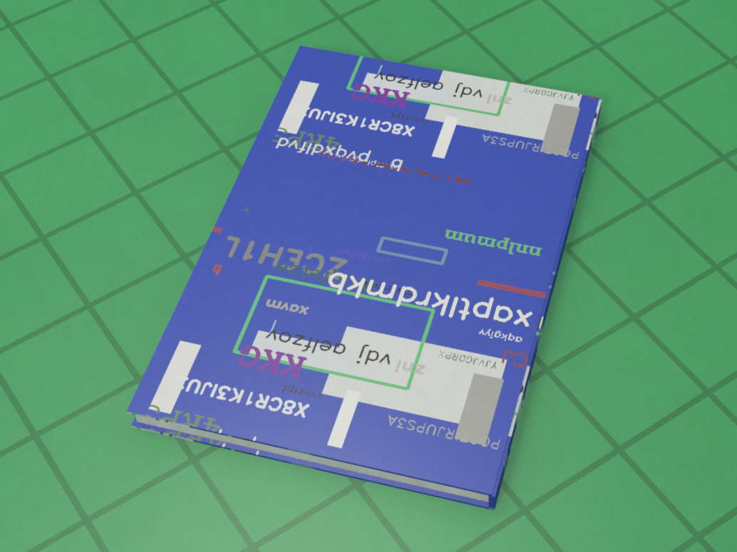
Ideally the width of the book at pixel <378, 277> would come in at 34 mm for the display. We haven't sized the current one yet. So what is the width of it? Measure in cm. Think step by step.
Depth ≈ 52.7 cm
Opposite edges: (216, 222), (547, 311)
Apparent span = √((547 - 216)² + (311 - 222)²) = 343 px
Focal length ≈ 1440 px
Physical span = depth · apparent span / focal length = 52.7 · 343 / 1440 = 12.6 cm
